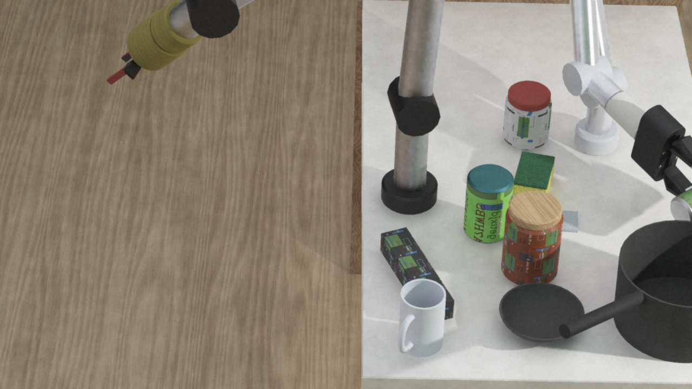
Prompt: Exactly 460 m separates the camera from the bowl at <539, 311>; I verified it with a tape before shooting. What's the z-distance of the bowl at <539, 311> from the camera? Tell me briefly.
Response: Roughly 3.05 m. The 460 m figure must have the wrong number or unit.

